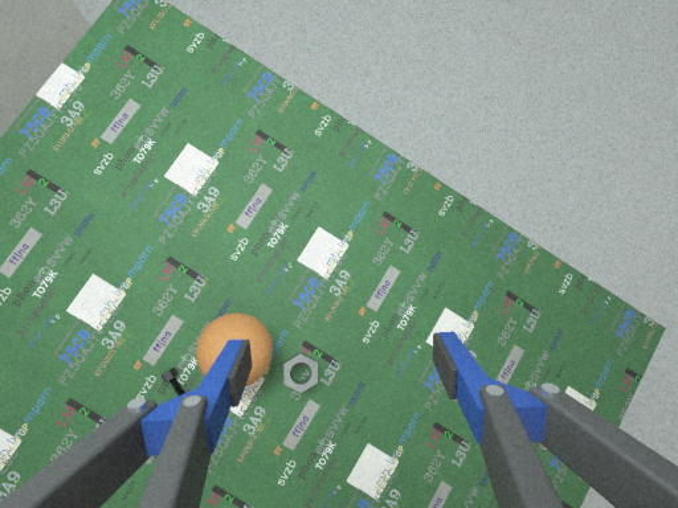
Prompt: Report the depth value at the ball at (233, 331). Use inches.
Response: 13.3

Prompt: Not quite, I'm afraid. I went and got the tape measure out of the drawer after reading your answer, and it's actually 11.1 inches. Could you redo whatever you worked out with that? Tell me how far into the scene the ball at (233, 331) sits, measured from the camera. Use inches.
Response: 11.1

